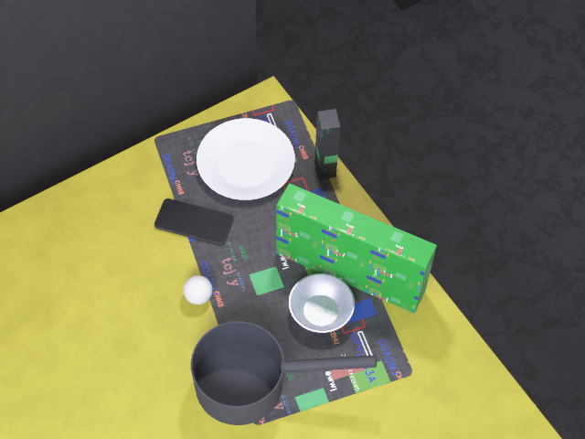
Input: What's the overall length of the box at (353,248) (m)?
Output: About 0.31 m, I think.
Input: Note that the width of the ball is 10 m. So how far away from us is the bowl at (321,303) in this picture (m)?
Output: Looks like 2.22 m.
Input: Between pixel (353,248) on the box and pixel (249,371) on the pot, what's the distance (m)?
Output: Just about 0.31 m.
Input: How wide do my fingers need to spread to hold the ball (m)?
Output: It looks closer to 0.05 m, so I'd double-check that 10 m.
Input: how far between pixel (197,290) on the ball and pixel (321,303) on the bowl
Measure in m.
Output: Close to 0.24 m.
